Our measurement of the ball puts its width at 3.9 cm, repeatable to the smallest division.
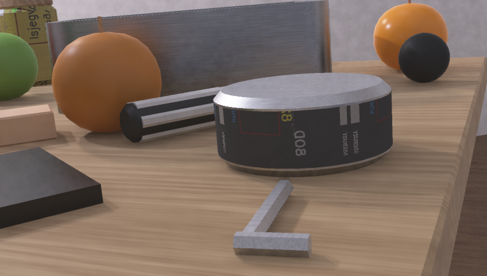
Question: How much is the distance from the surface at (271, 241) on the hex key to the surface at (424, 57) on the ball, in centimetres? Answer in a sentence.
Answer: The Euclidean distance from the surface at (271, 241) on the hex key to the surface at (424, 57) on the ball measures 32.9 cm.

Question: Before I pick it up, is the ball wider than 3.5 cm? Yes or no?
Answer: Yes.

